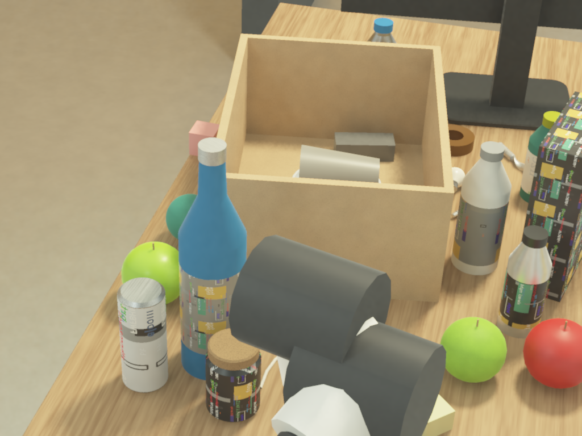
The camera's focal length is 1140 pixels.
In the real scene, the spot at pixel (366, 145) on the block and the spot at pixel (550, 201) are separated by 1.3 feet, point to point.
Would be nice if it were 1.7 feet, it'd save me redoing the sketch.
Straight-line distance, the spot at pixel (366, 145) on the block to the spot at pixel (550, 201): 1.3 feet.
